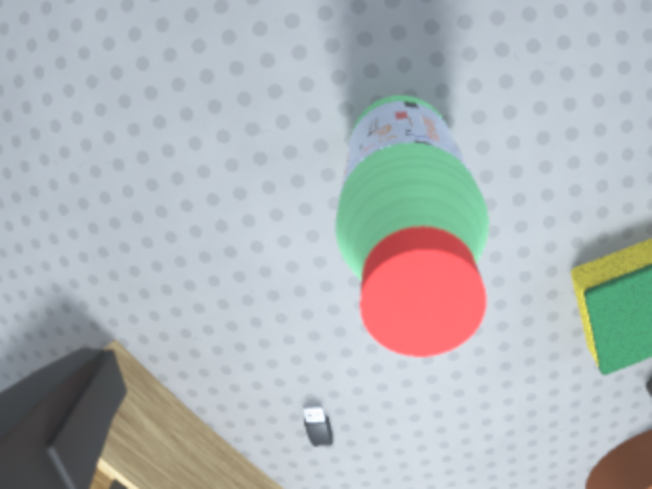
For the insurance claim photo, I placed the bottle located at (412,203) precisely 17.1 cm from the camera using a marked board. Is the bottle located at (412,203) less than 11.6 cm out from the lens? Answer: No.
